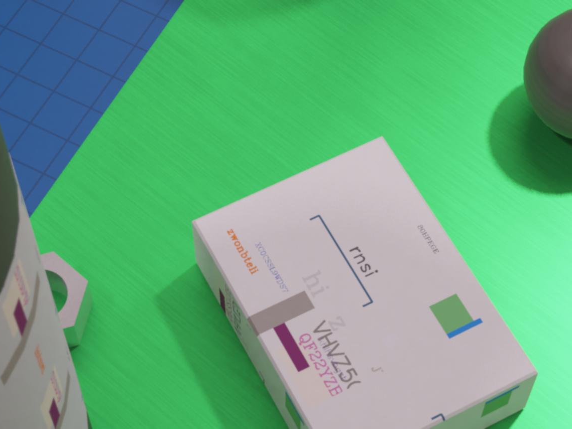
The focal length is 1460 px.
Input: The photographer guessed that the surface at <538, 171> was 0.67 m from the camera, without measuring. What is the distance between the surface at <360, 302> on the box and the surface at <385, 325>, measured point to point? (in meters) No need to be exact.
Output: 0.01
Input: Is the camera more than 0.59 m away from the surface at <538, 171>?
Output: No.
